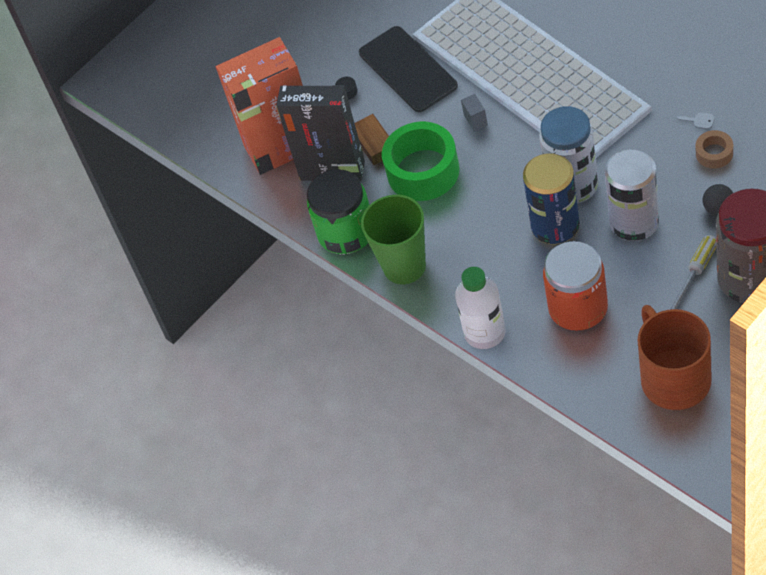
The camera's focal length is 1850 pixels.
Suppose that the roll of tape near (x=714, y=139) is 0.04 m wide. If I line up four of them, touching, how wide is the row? 0.16 m
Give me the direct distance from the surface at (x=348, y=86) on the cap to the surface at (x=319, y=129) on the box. about 0.15 m
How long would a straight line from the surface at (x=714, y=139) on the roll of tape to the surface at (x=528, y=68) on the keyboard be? about 0.24 m
